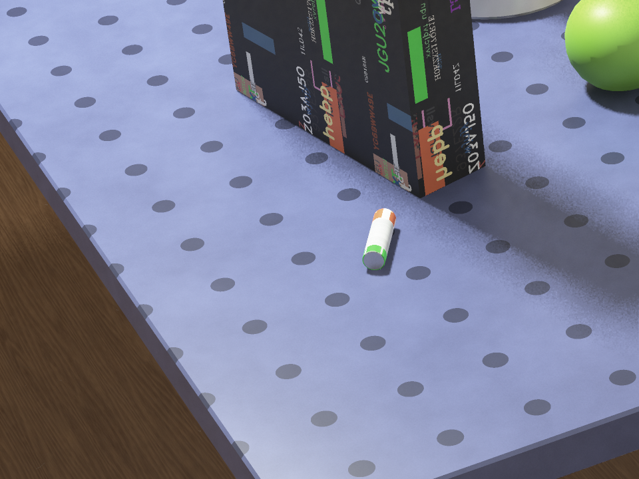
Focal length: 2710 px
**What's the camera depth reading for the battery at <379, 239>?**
1.68 metres

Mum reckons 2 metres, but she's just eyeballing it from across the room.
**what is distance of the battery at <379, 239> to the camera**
1.68 metres

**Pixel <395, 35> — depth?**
1.69 metres

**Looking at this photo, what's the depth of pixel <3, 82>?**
1.95 metres

